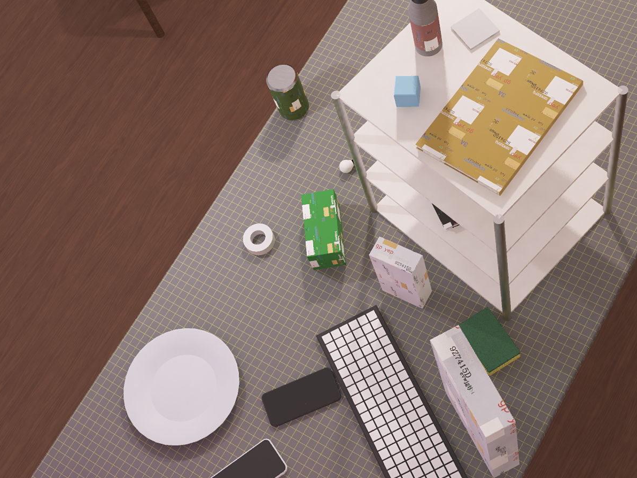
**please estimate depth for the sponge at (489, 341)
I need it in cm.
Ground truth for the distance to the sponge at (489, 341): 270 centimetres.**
270 centimetres.

